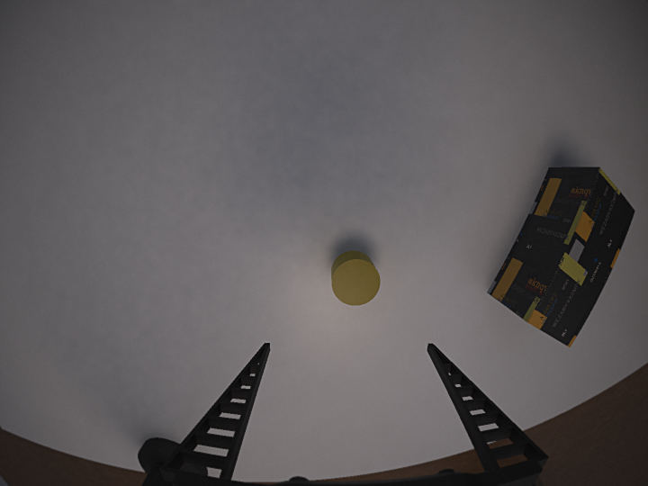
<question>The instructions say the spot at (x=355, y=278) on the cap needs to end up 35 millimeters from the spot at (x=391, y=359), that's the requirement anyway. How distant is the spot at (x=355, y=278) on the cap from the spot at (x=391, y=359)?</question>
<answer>97 millimeters</answer>
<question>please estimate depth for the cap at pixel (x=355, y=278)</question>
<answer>216 millimeters</answer>
